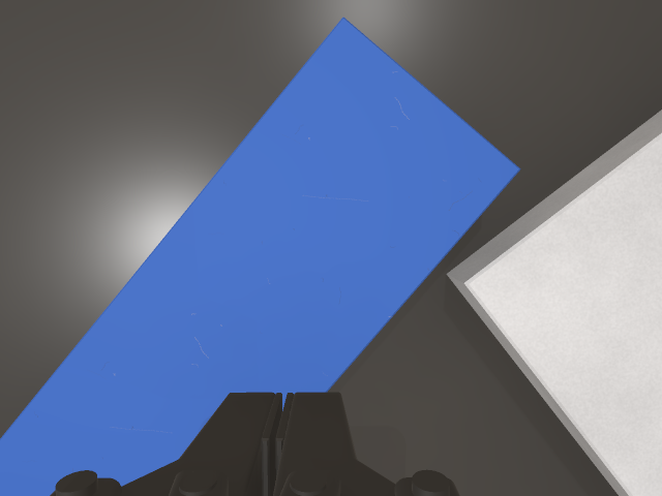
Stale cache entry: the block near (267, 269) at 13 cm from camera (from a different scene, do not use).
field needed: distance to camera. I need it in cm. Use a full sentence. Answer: The block near (267, 269) has a depth from the camera of 11.2 cm.
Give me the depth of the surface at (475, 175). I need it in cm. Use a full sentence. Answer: The distance from the camera to the surface at (475, 175) is 10.9 cm.
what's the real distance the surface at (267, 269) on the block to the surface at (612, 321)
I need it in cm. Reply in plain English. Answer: Straight-line distance, the surface at (267, 269) on the block to the surface at (612, 321): 9.3 cm.
